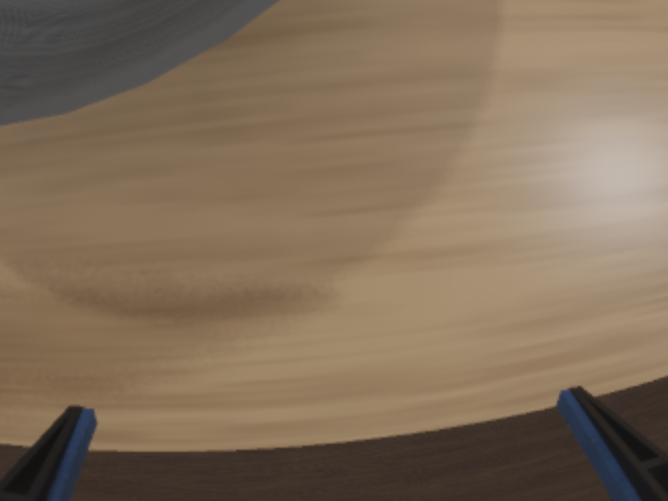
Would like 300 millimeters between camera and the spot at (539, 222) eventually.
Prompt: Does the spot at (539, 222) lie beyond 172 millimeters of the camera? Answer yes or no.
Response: No

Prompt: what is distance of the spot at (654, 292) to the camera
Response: 155 millimeters

